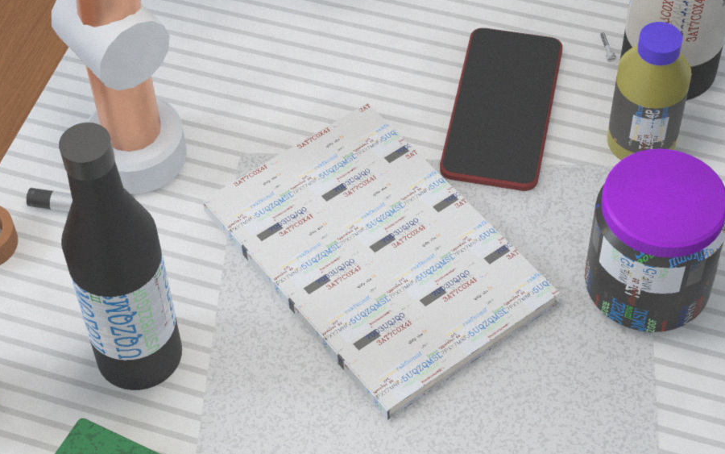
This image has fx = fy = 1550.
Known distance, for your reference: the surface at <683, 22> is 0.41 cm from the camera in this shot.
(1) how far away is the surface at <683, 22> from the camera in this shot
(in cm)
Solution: About 113.4 cm, going by the photo. Is 0.41 cm a typo?
